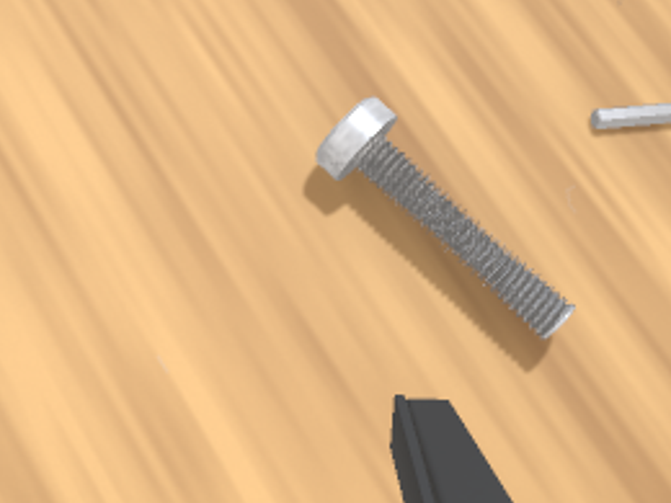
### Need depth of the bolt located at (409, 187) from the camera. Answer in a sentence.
The distance between the lens and the bolt located at (409, 187) is 181 mm.

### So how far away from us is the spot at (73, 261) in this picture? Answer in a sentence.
Relative to the camera, the spot at (73, 261) sits at a depth of 175 mm.

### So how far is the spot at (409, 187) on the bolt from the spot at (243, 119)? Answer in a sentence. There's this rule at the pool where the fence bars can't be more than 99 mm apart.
Between the spot at (409, 187) on the bolt and the spot at (243, 119), the distance is 33 mm.

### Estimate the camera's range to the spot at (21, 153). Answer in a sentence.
The camera is separated from the spot at (21, 153) by 179 mm.

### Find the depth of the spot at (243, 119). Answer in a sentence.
The camera sees the spot at (243, 119) at a depth of 189 mm.

